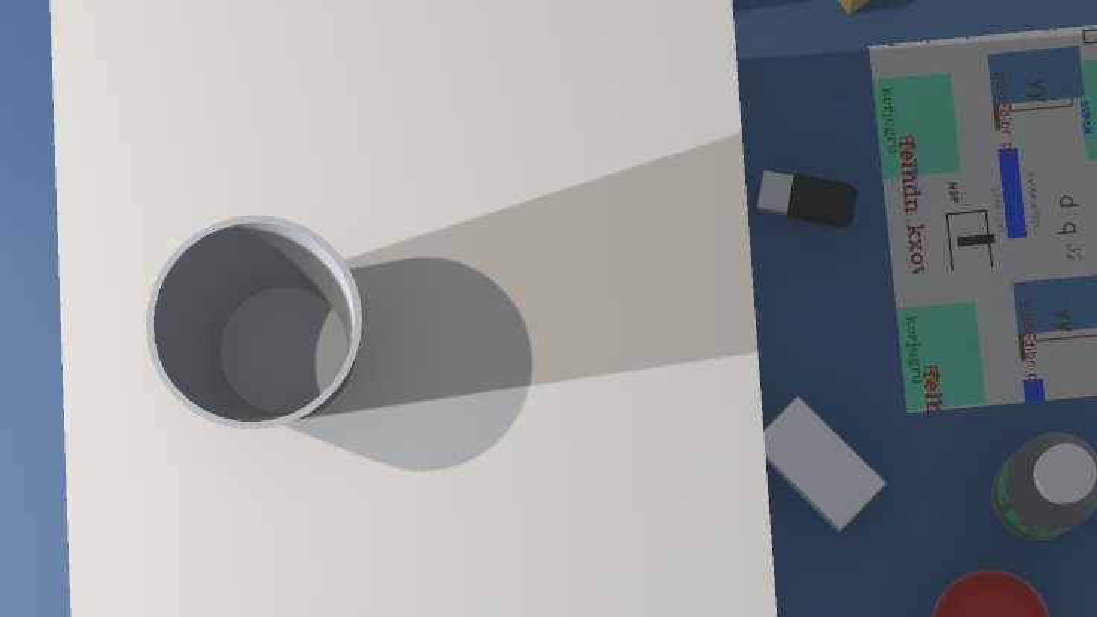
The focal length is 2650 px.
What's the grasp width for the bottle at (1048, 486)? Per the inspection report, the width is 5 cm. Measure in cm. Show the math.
Real size = 5.0 cm (your figure)
So the width is 5.0 cm.
